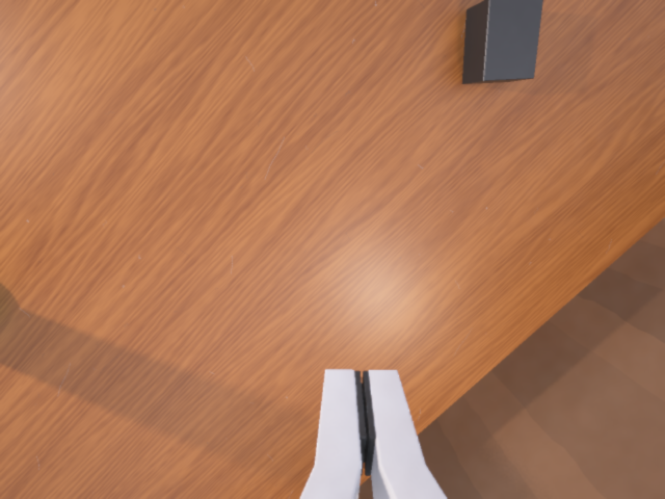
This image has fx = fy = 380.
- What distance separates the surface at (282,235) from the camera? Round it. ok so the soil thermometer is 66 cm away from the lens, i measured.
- The camera depth at the surface at (282,235) is 35 cm.
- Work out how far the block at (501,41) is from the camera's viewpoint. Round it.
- The range from the camera to the block at (501,41) is 29 cm.
